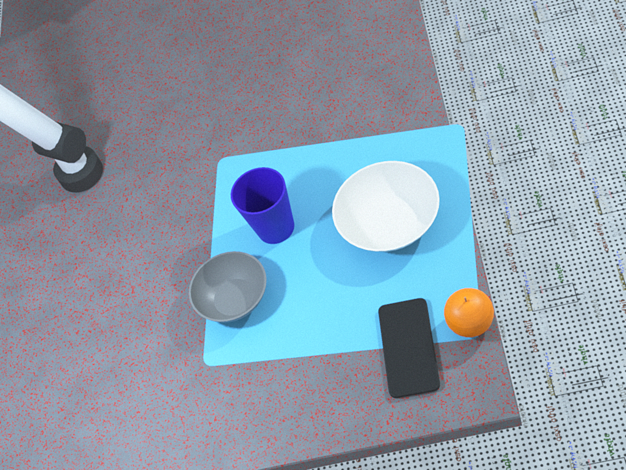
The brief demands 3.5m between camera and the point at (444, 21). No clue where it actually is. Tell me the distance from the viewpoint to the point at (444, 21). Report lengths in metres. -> 3.07m
